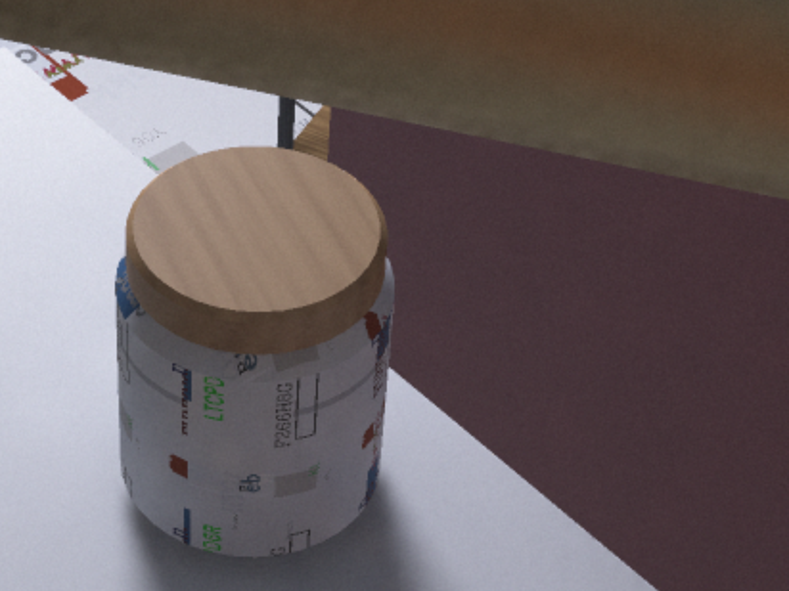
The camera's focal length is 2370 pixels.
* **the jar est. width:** 0.071 metres.
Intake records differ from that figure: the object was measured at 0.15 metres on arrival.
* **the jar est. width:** 0.15 metres.
